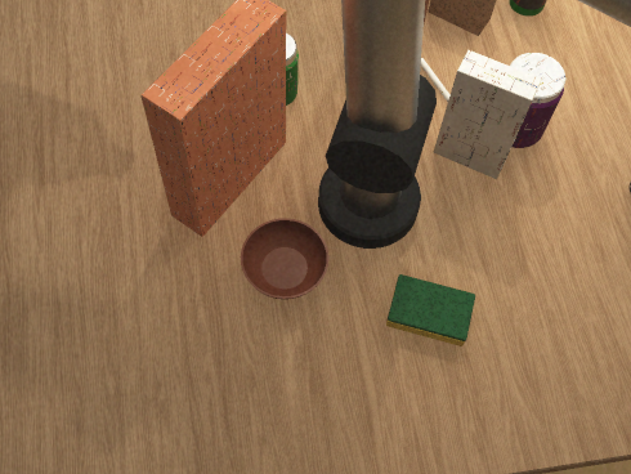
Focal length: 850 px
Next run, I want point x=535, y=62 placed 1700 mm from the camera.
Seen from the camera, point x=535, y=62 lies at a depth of 1142 mm.
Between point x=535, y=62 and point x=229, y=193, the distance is 446 mm.
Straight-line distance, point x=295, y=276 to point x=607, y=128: 515 mm.
